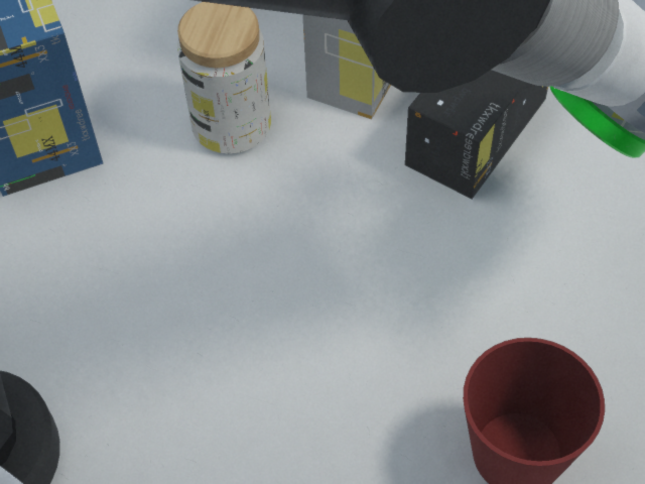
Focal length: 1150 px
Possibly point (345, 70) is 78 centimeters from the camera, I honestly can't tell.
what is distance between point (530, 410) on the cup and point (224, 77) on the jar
33.9 centimeters.
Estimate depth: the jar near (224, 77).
87.8 centimeters.
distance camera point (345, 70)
94.3 centimeters.
